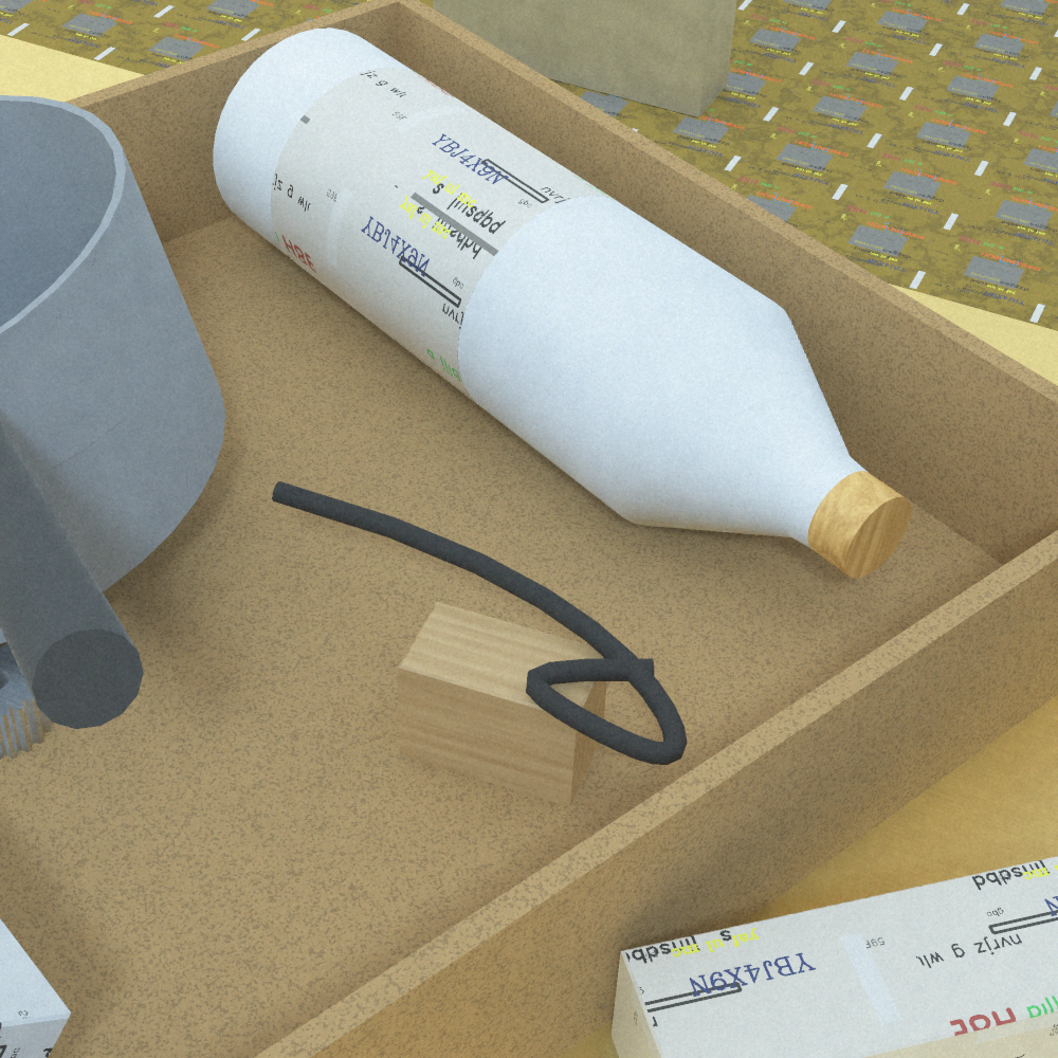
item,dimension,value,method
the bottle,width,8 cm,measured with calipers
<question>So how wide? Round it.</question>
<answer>8 cm.</answer>
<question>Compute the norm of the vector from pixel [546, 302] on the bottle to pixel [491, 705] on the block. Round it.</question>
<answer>14 cm.</answer>
